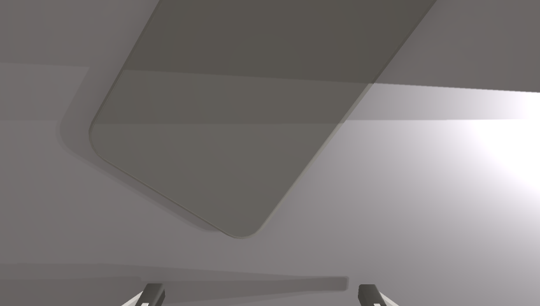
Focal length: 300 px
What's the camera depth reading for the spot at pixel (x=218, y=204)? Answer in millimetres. 120
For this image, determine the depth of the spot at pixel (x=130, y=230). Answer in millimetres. 132
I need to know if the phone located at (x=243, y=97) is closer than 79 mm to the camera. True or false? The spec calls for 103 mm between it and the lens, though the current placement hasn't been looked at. false
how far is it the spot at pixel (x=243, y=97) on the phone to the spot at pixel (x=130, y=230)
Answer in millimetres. 77
